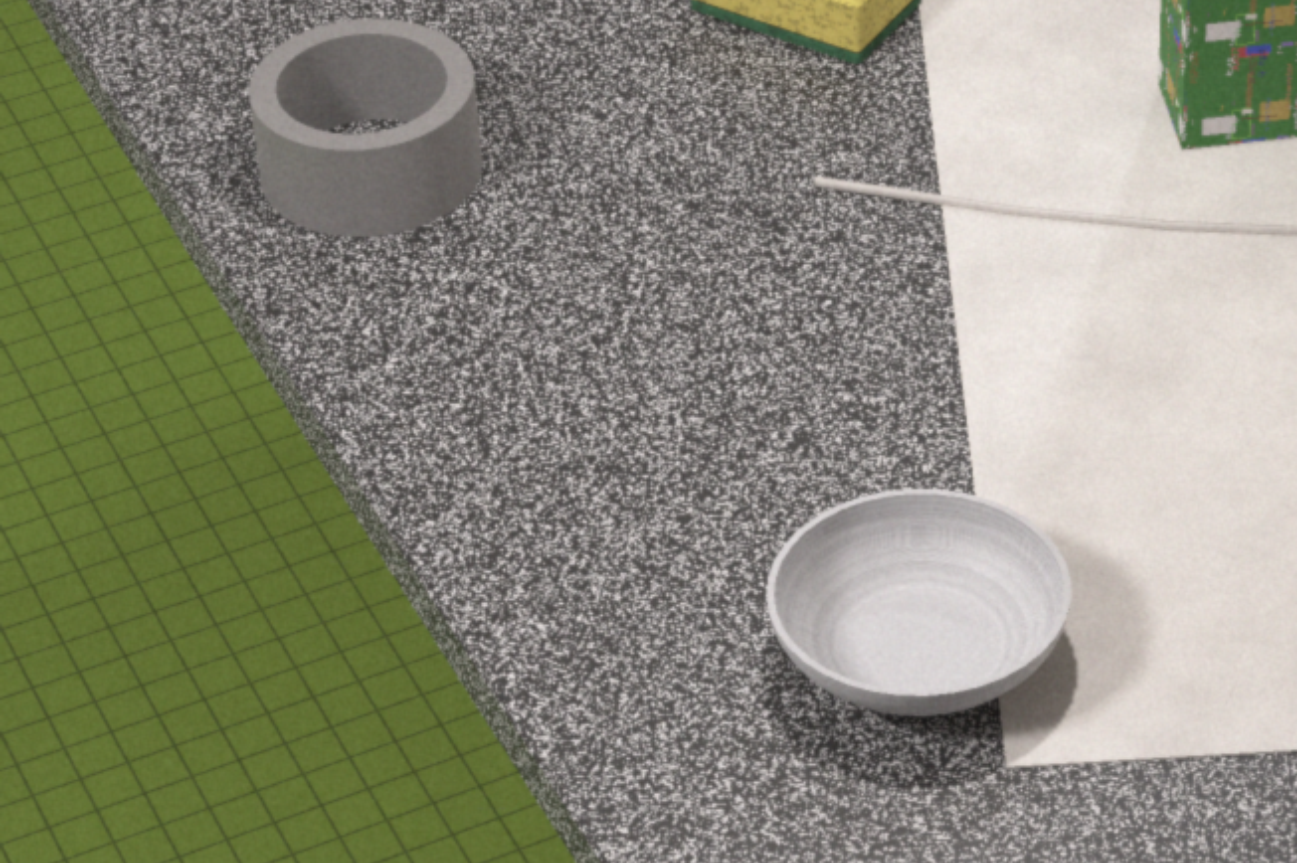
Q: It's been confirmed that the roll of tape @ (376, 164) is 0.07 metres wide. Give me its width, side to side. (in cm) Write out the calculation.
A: Physical size = 7.0 cm (from the question)
There's nothing to calculate: the width is 7.0 cm.
